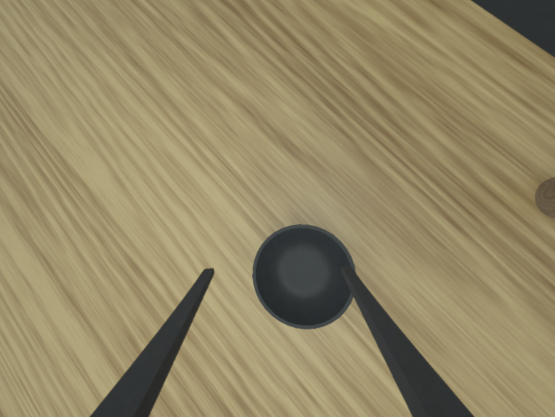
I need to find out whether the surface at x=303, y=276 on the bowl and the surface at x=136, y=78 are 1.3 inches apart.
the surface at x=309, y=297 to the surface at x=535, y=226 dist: 7.4 inches
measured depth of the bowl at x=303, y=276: 7.4 inches
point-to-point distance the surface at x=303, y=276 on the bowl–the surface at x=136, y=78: 11.3 inches
